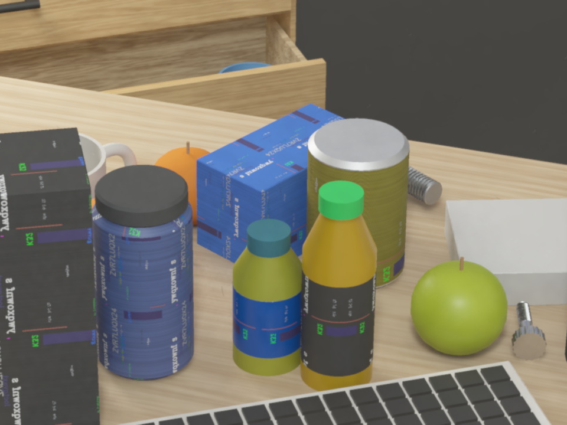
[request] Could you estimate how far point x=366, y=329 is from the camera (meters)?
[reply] about 1.53 meters
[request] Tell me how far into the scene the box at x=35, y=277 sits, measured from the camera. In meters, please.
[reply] about 1.42 meters
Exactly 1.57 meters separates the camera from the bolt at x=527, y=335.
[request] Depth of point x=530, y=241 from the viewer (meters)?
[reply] about 1.66 meters
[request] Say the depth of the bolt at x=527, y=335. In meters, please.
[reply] 1.57 meters
